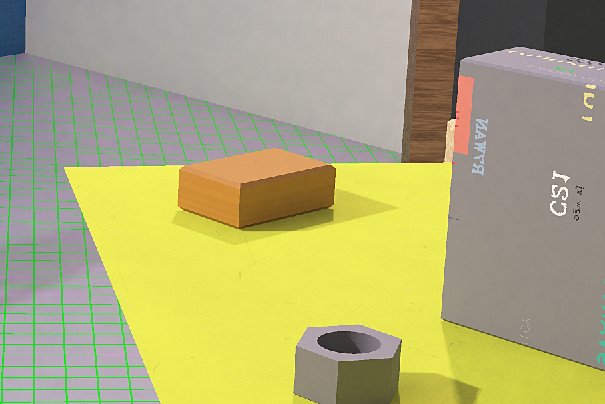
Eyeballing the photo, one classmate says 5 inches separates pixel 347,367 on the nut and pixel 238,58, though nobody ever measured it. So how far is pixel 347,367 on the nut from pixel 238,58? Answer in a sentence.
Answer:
In the real scene, pixel 347,367 on the nut and pixel 238,58 are separated by 148.3 inches, point to point.
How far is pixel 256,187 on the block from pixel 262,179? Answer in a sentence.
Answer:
Going straight from pixel 256,187 on the block to pixel 262,179 covers 0.2 inches.
